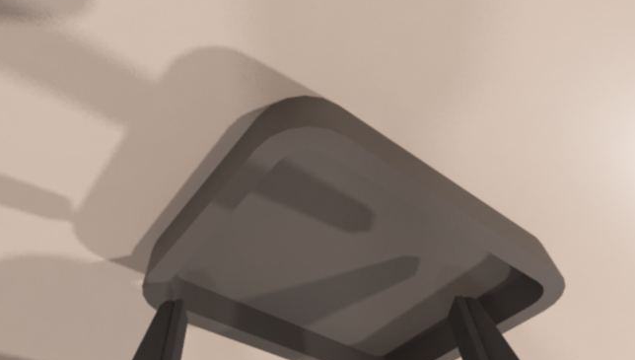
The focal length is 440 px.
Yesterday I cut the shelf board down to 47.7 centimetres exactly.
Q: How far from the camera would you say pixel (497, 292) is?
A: I'd say 13.7 centimetres.
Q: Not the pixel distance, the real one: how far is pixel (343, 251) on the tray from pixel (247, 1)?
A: Looks like 7 centimetres.
